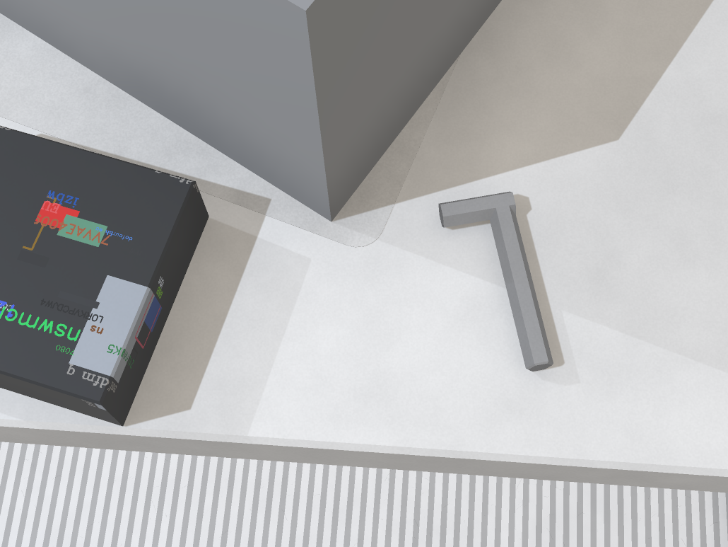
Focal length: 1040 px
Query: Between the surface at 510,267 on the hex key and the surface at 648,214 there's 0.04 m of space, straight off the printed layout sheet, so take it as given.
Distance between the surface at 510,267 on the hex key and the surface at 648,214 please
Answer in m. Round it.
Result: Measured in 3D, the distance from the surface at 510,267 on the hex key to the surface at 648,214 is 0.04 m.
